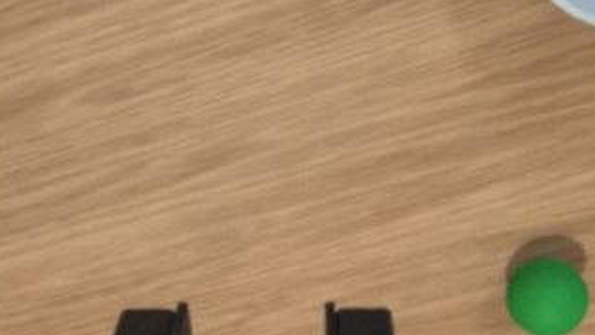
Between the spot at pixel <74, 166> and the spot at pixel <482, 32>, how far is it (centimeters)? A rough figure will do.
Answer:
21 centimetres
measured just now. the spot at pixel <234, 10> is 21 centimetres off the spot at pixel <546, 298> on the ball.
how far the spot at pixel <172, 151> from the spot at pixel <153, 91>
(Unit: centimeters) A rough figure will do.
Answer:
3 centimetres
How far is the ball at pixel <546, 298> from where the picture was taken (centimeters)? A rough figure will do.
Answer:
34 centimetres
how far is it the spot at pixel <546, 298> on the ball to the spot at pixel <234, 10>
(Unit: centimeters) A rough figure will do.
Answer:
21 centimetres
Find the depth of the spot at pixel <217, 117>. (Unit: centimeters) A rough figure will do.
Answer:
34 centimetres
